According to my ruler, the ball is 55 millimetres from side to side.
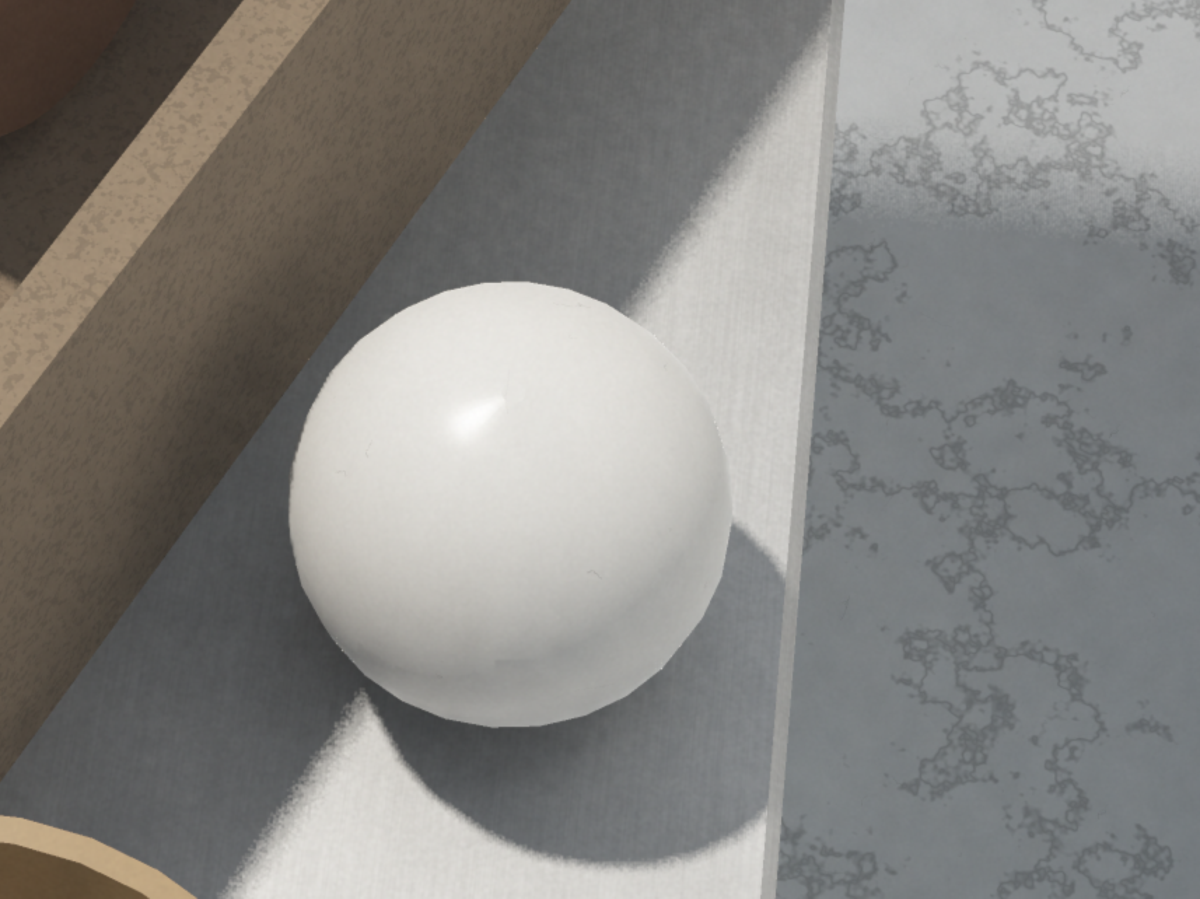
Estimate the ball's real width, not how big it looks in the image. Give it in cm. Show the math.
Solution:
Physical span ≈ 5.5 cm (given)
There's nothing to calculate: the width is 5.5 cm.
